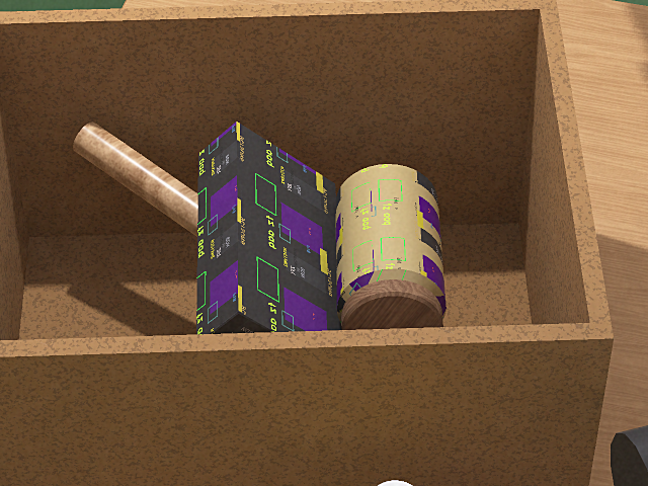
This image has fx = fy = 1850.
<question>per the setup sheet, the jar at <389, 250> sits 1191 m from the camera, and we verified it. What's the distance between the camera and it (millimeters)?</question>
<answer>1191 m can't be right. It looks like about 1191 millimetres.</answer>
